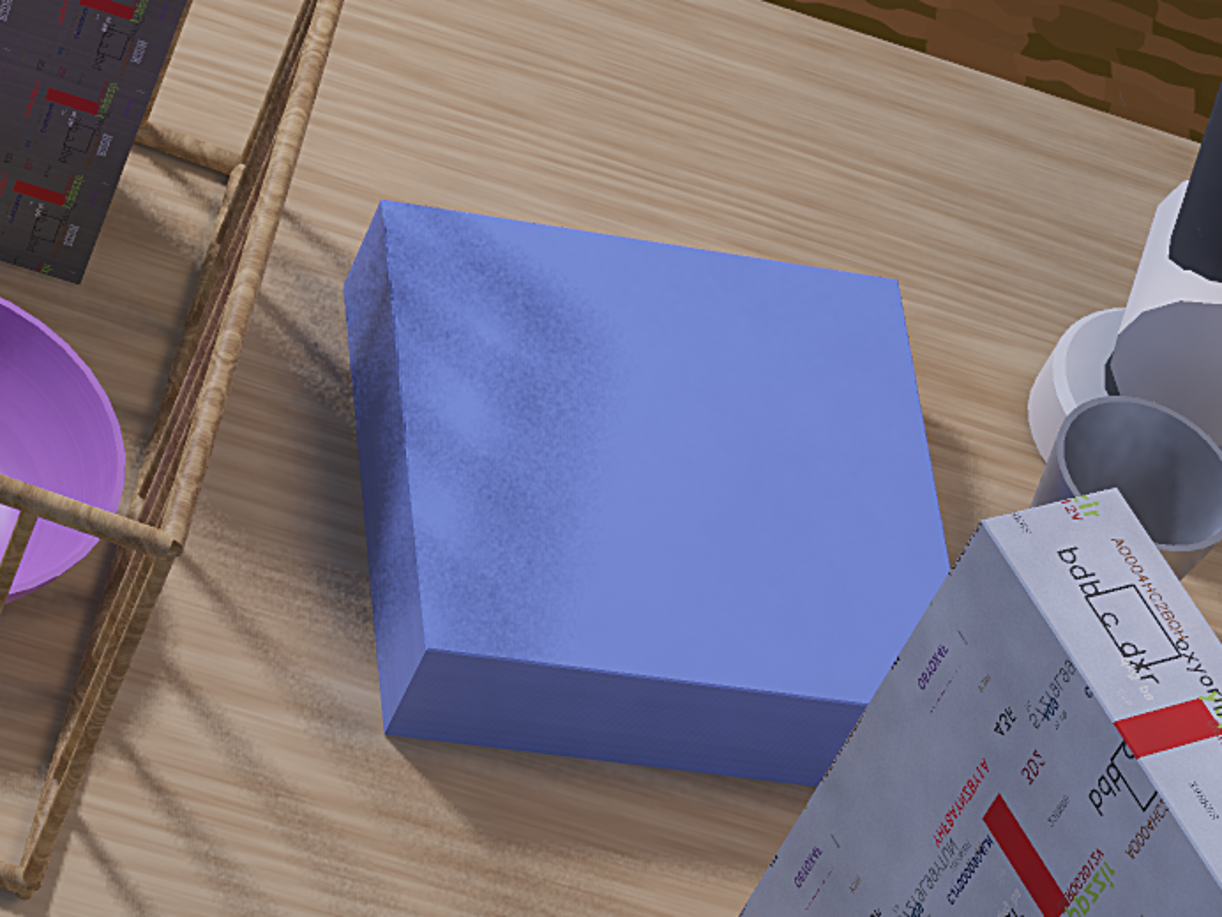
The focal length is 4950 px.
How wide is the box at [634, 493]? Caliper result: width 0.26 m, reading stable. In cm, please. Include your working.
Actual size = 26.0 cm, as given
There's nothing to calculate: the width is 26.0 cm.
